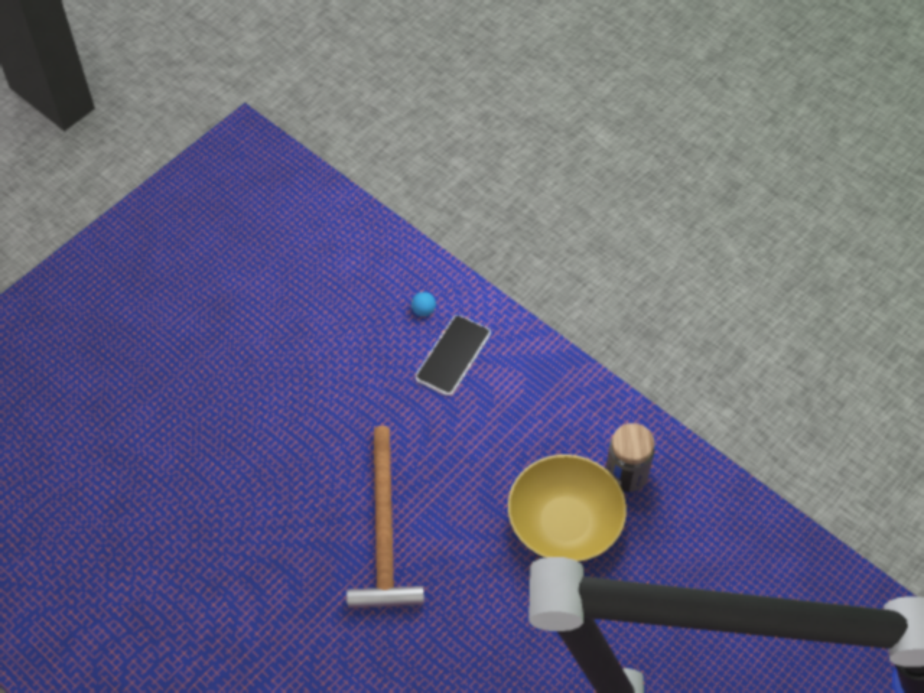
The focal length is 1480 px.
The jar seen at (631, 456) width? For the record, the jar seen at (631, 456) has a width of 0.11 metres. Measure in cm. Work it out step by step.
Actual span ≈ 11.0 cm (your figure)
There's nothing to calculate: the width is 11.0 cm.
